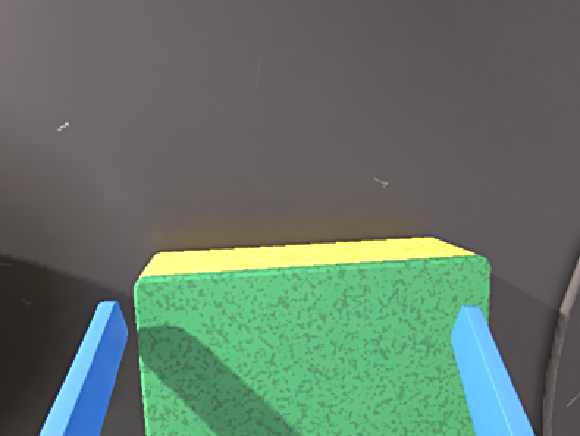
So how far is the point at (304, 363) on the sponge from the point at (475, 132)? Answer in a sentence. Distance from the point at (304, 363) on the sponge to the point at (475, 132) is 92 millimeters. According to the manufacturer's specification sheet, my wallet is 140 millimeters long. Measured point to point, the point at (304, 363) on the sponge and the point at (475, 132) are 92 millimeters apart.
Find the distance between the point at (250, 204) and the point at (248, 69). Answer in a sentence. A straight line from the point at (250, 204) to the point at (248, 69) would be 40 millimeters long.
